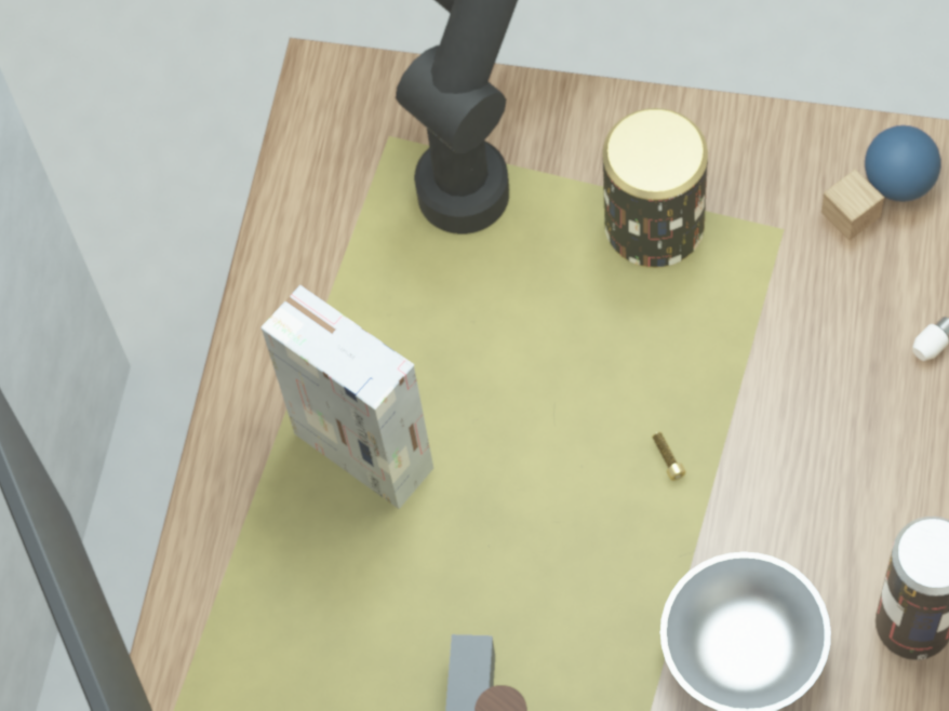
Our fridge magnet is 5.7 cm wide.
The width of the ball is 5 cm.
